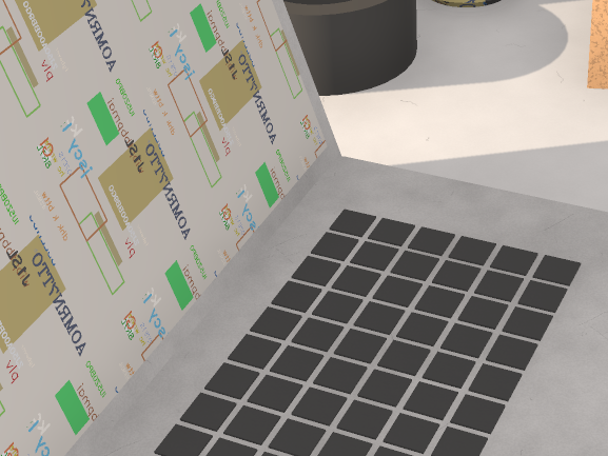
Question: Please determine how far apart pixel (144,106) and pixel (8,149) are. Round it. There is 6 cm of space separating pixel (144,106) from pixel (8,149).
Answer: 6 cm

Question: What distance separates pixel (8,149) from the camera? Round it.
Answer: 38 cm

